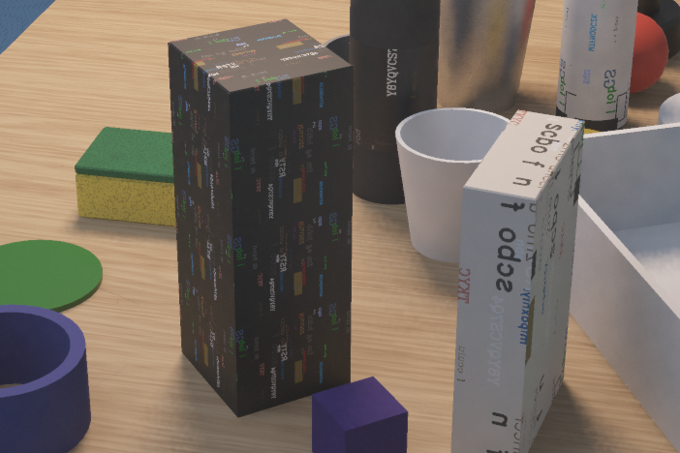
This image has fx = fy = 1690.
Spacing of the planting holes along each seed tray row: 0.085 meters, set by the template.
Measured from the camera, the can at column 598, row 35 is 1.21 meters away.
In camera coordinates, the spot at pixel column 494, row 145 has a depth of 0.86 meters.
